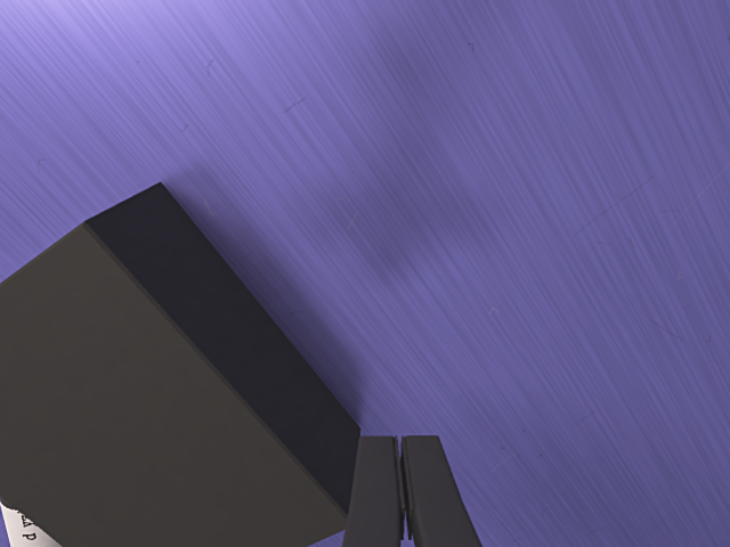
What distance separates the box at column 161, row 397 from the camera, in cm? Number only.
13.5
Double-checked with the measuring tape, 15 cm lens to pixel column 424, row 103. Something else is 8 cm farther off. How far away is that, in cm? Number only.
23
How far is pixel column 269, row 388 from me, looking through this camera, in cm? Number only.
15.4
